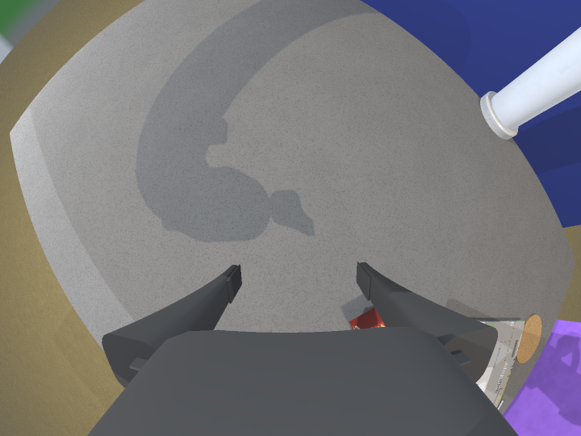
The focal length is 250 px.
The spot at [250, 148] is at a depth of 27 cm.
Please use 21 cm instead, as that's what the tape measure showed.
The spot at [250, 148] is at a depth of 21 cm.
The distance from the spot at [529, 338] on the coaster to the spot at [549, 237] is 15 cm.
